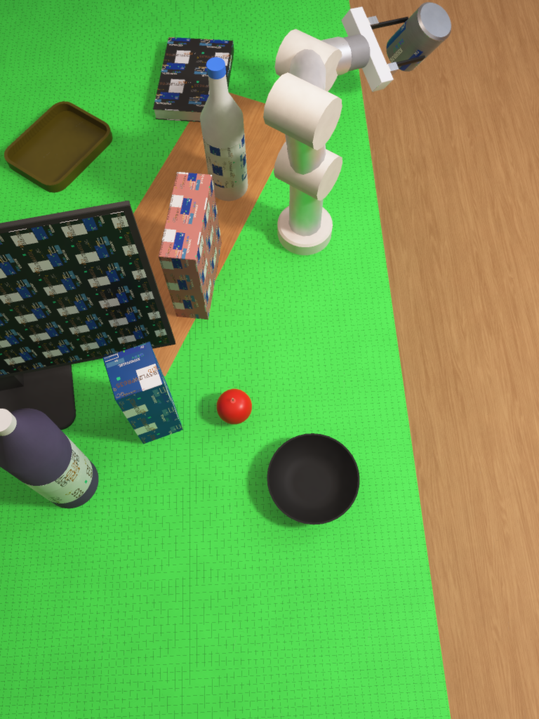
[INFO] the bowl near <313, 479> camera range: 109 cm
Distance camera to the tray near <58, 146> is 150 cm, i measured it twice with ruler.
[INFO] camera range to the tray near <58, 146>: 150 cm
